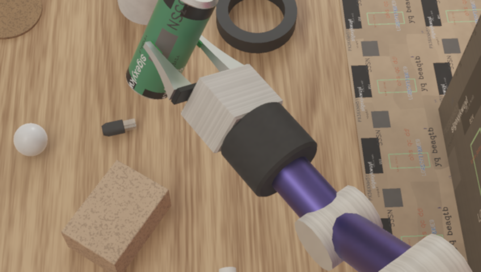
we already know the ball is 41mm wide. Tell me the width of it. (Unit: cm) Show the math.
True size ≈ 4.1 cm, as given
There's nothing to calculate: the width is 4.1 cm.
